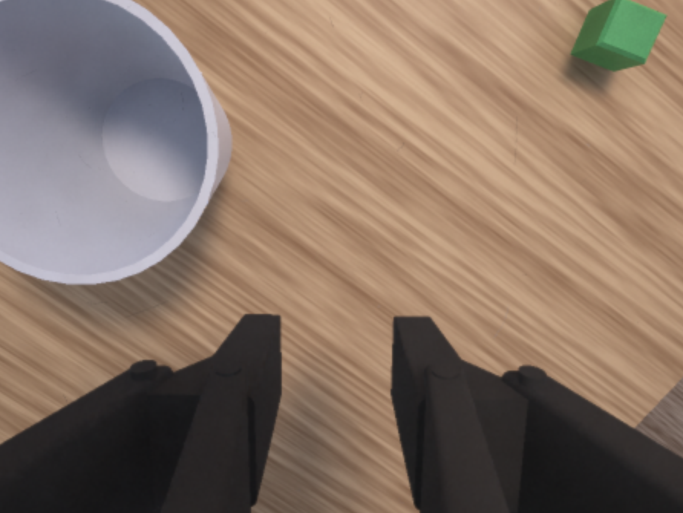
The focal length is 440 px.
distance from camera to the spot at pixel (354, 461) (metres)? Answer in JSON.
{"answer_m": 0.238}

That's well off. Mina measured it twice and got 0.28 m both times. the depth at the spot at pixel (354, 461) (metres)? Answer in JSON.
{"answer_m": 0.28}

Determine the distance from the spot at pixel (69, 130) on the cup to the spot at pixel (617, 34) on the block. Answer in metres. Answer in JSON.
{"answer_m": 0.258}

